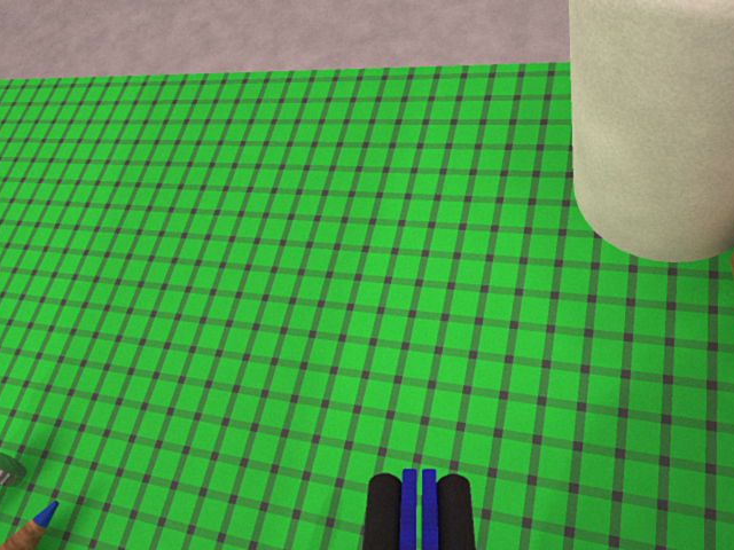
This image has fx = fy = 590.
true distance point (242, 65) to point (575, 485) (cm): 164
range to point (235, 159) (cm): 21
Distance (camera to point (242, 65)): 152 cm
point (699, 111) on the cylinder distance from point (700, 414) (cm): 7
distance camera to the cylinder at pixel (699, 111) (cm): 9
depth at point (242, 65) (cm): 152
